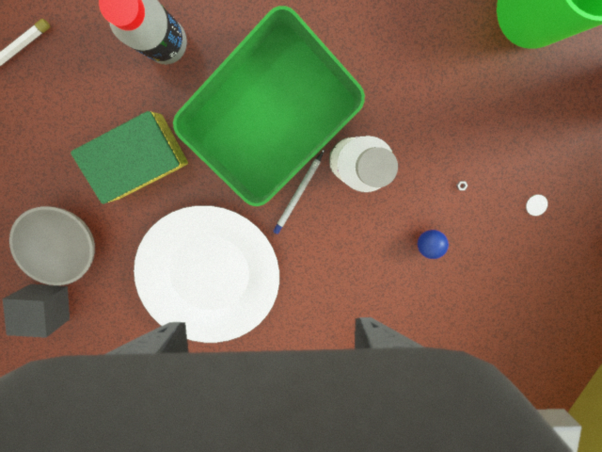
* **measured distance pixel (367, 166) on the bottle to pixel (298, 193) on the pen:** 15cm
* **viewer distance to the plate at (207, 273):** 43cm
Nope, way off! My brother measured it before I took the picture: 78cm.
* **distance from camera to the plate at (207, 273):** 78cm
